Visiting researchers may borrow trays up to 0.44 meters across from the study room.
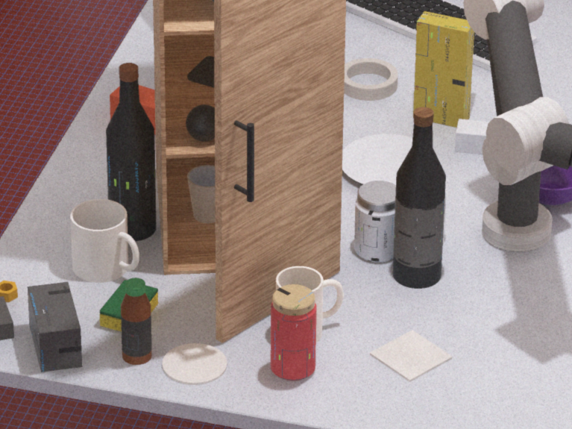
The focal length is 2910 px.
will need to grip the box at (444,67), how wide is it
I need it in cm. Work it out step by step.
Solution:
Depth ~ 485.4 cm
Edges: (415, 68), (471, 71)
Span in pixels = sqrt((471 - 415)**2 + (71 - 68)**2) = 56 px
Physical span = depth * span in pixels / focal length = 485.4 * 56 / 2910 = 9.3 cm
